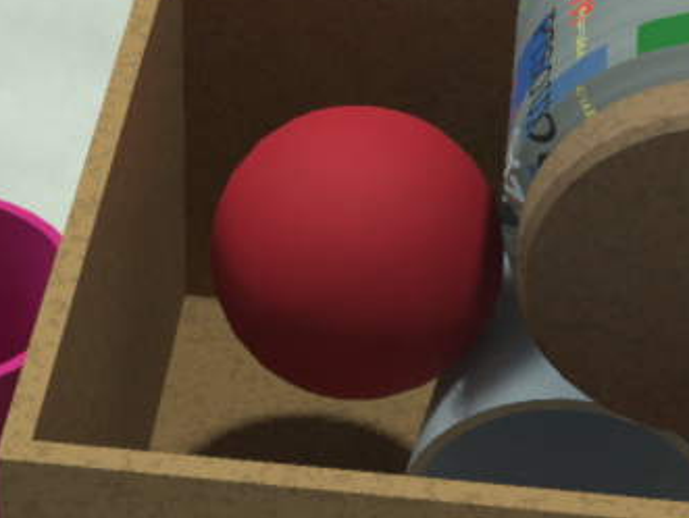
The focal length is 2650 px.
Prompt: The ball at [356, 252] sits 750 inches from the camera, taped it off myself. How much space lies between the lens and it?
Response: 750 inches can't be right. It looks like about 22.4 inches.

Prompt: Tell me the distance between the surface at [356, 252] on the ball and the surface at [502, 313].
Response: 2.1 inches

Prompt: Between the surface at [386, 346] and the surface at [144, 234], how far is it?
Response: 3 inches

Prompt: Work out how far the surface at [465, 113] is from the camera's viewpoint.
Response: 26.2 inches

